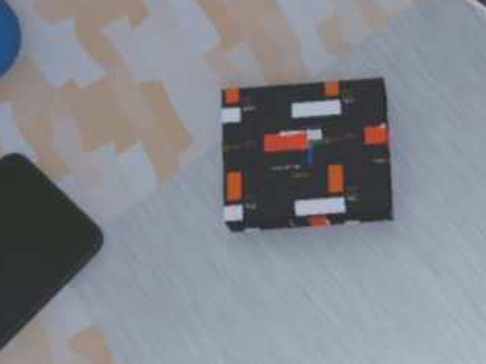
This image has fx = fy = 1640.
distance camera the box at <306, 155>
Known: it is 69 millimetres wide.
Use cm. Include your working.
True size ≈ 6.9 cm, as given
Edges: (223, 161), (389, 148)
Size in the image = sqrt((389 - 223)^2 + (161 - 148)^2) = 167 px
Distance = focal length * true size / size in the image = 1640 * 6.9 / 167 = 67.8 cm
